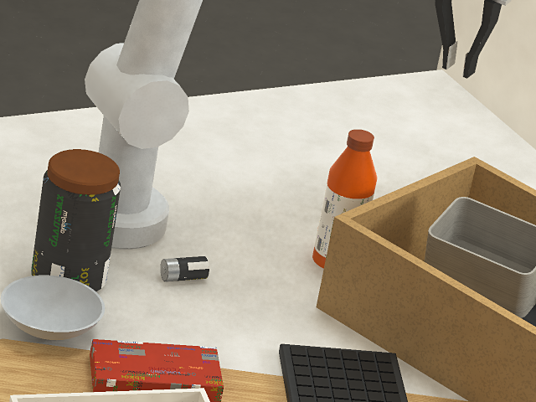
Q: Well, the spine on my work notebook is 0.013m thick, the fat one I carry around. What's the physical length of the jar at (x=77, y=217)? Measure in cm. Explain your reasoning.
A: Depth: about 253.0 cm
Endpoints: (67, 277), (86, 150)
Size in pixels = sqrt((86 - 67)^2 + (277 - 150)^2) = 128 px
Focal length: about 2310 px
Physical size = depth * size in pixels / focal length = 253.0 * 128 / 2310 = 14.0 cm
